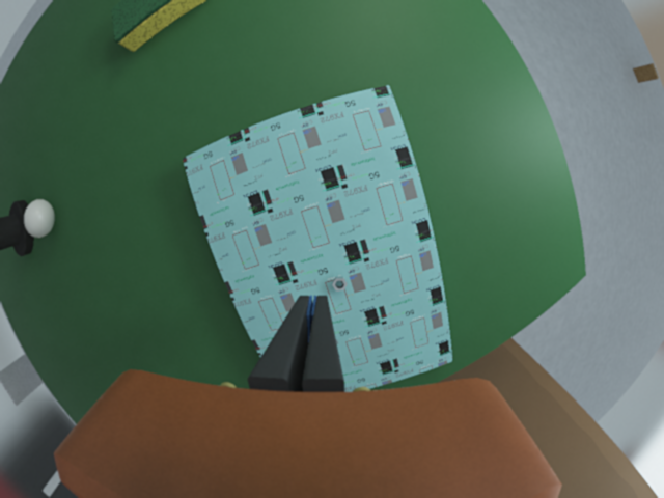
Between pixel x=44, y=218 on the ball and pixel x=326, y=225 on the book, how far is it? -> 348 mm.
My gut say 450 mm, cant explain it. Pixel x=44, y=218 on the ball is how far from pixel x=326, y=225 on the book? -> 348 mm.
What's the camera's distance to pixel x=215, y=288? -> 218 mm.
